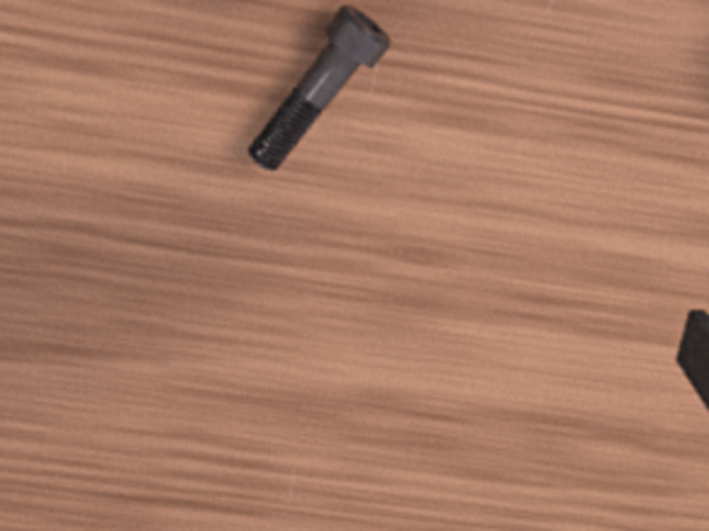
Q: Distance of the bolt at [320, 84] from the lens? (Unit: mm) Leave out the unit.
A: 177
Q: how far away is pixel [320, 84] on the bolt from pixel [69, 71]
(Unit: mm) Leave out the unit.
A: 67
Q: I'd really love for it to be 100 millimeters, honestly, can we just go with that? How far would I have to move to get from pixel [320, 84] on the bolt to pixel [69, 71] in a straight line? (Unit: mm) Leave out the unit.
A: 67
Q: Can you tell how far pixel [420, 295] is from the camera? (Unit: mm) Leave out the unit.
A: 228
